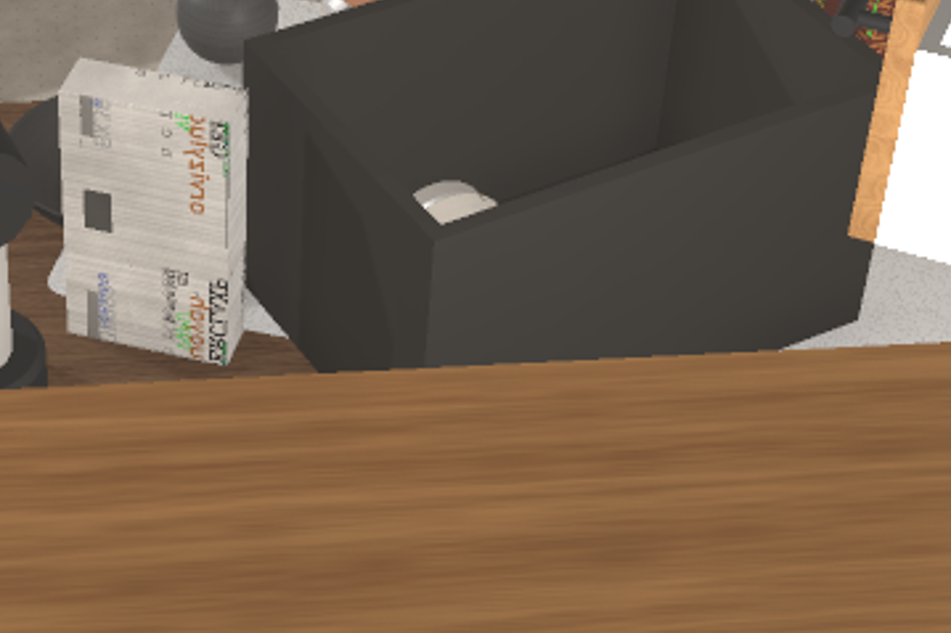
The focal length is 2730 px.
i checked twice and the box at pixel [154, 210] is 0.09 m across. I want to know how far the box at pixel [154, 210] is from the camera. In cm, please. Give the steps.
Actual span = 9.0 cm (given)
Opposite edges: (65, 210), (245, 213)
Apparent span = √((245 − 65)² + (213 − 210)²) = 180 px
Depth = focal length × actual span / apparent span = 2730 × 9.0 / 180 = 136.5 cm
